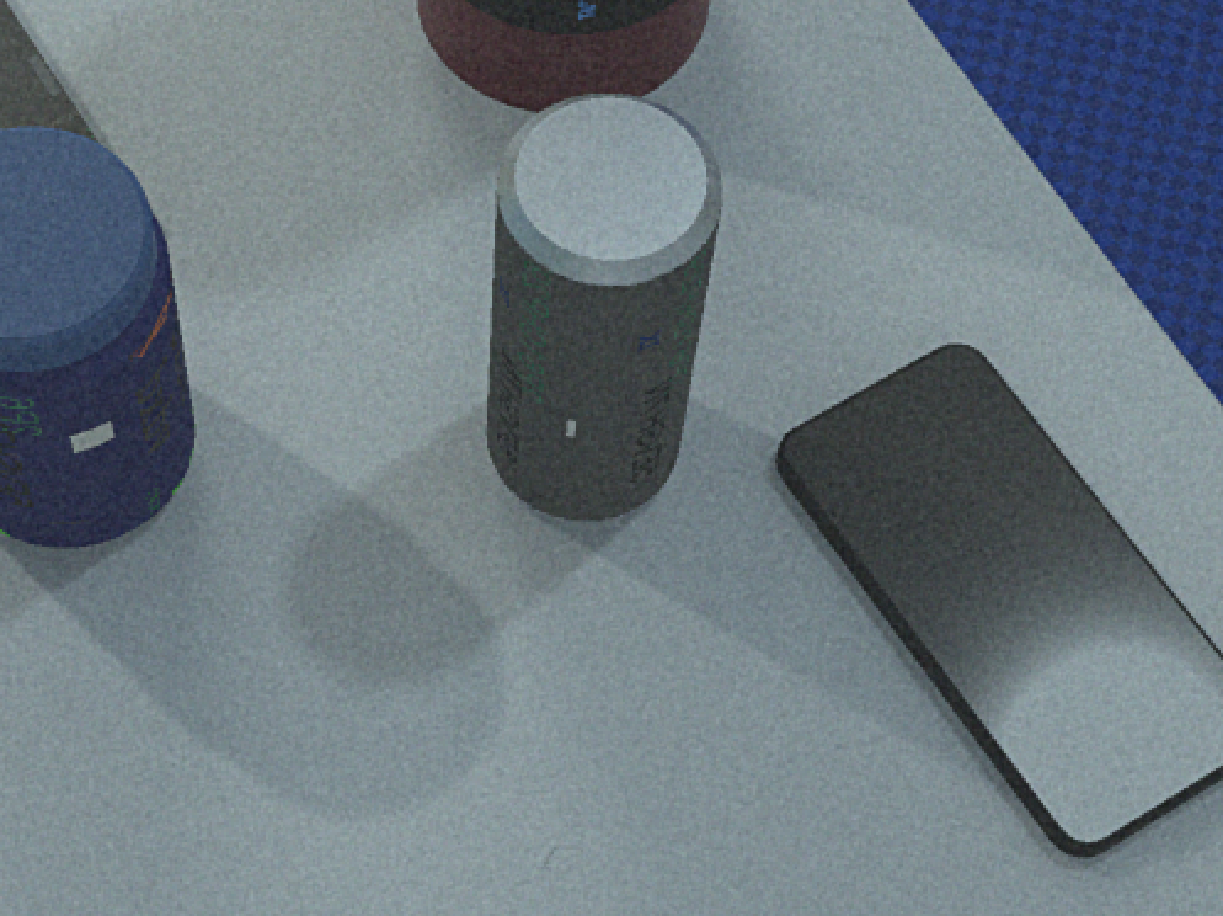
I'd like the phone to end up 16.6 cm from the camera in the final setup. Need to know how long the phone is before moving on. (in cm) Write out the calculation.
Distance from the camera ~ 75.8 cm
Edge pixels: (869, 386), (1179, 803)
Size in the image = sqrt((1179 - 869)**2 + (803 - 386)**2) = 520 px
Focal length ~ 2860 px
Actual size = distance from the camera * size in the image / focal length = 75.8 * 520 / 2860 = 13.8 cm
